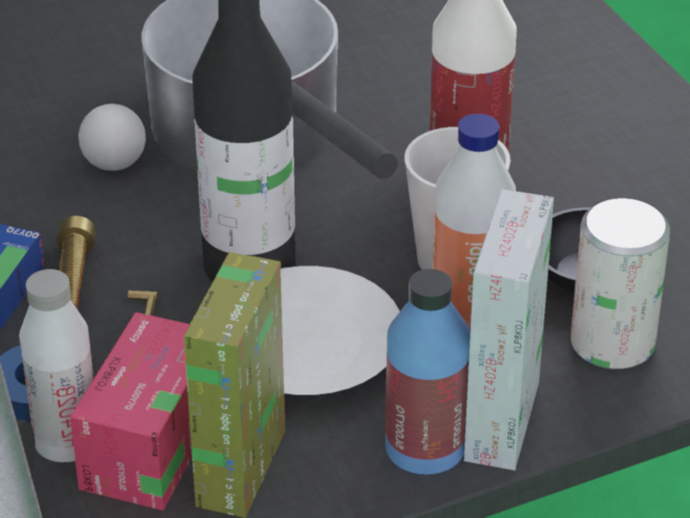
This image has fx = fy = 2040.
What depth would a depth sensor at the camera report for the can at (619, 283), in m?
1.51 m or so.
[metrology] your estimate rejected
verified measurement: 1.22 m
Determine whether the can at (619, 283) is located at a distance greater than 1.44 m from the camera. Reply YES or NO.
NO.
